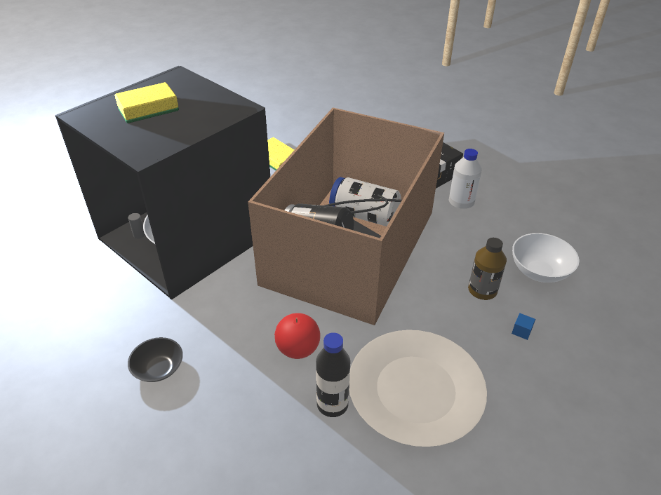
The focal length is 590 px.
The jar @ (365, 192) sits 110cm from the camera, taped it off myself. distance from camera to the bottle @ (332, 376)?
76.4cm
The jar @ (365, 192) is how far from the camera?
110cm
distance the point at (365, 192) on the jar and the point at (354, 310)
25.4cm
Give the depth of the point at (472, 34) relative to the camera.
181.5cm
